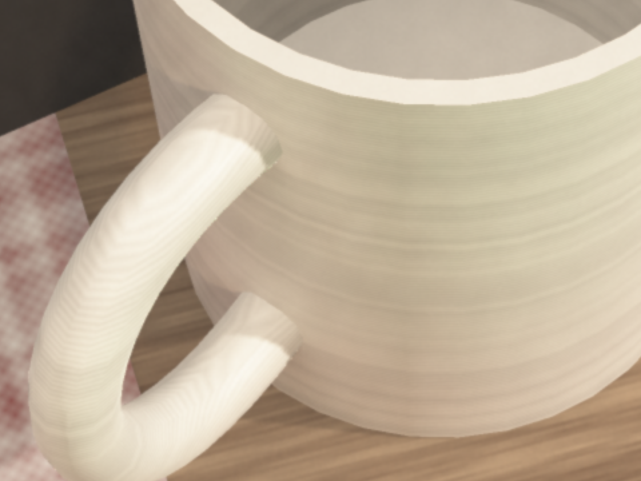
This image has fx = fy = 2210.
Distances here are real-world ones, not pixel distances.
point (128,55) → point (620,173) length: 0.1 meters
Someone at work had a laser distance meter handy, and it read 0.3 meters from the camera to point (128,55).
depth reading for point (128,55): 0.3 meters
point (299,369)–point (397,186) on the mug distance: 0.05 meters
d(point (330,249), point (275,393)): 0.04 meters
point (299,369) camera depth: 0.27 meters
